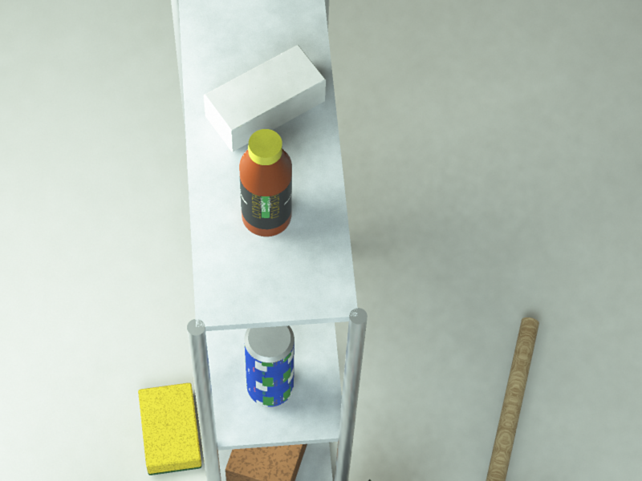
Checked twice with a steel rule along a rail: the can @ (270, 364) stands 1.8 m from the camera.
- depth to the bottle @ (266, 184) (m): 1.5
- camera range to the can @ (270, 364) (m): 1.8
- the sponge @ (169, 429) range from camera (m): 2.3
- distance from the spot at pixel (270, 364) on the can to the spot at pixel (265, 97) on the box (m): 0.3
